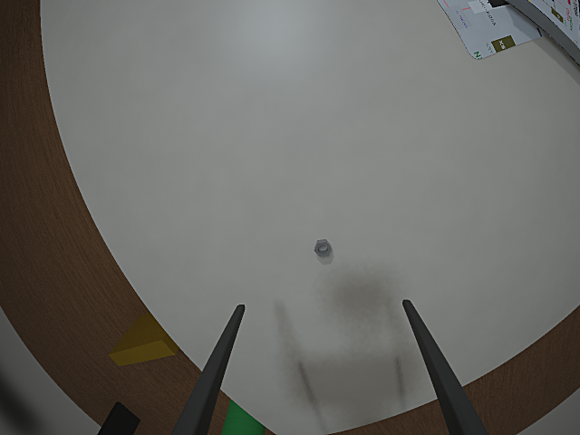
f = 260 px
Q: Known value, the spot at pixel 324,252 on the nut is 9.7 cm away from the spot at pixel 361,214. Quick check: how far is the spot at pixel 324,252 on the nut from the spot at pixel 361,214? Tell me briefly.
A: 9.7 cm
